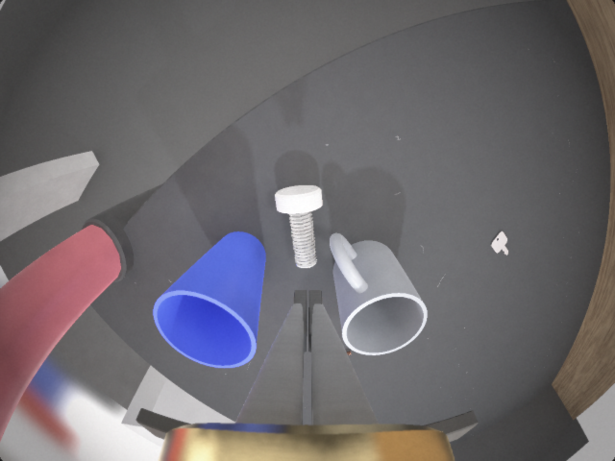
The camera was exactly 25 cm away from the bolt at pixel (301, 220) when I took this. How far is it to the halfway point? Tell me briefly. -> It works out to 12.5 cm.
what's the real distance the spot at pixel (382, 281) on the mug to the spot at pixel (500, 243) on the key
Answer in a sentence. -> Taking depth into account, the spot at pixel (382, 281) on the mug and the spot at pixel (500, 243) on the key are 25.4 cm apart.
